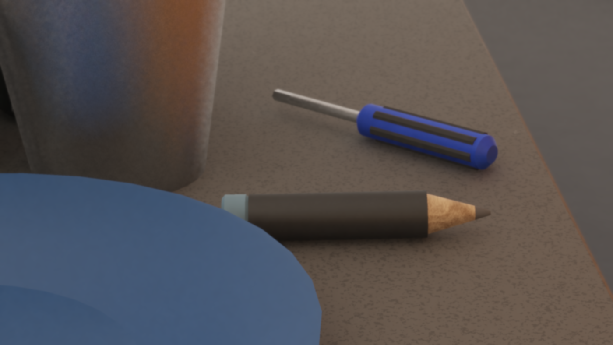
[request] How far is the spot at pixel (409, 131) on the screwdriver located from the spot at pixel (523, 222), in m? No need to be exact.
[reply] About 0.08 m.
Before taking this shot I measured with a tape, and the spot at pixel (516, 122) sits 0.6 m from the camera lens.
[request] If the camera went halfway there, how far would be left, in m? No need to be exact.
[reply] 0.3 m.
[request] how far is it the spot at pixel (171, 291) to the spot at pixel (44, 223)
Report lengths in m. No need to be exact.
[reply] About 0.06 m.
